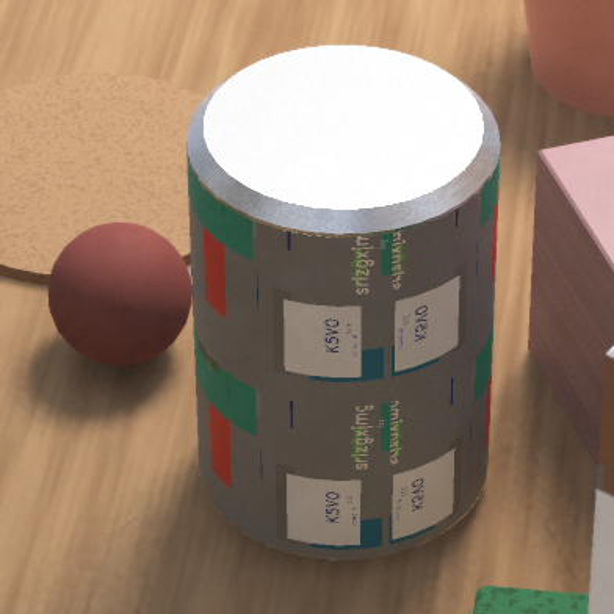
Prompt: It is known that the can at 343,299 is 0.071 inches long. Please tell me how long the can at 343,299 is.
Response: I think there's been a mix-up: it looks like 5 inches, not 0.071 inches.

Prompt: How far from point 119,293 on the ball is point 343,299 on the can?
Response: 4.3 inches

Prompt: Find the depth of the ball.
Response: 32.7 inches

